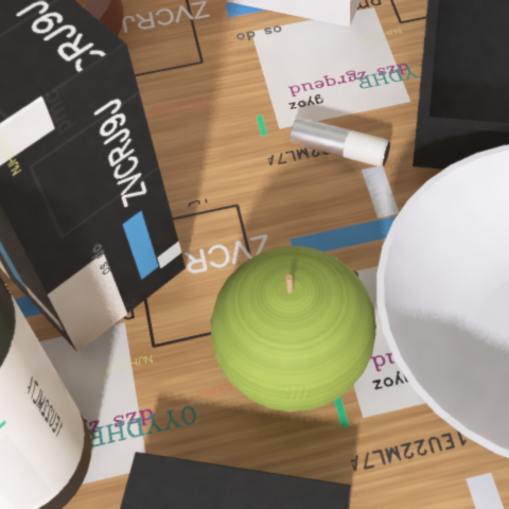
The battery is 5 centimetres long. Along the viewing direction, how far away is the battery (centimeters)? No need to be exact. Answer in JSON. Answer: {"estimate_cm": 48}
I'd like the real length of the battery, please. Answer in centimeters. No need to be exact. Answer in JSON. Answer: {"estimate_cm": 5}
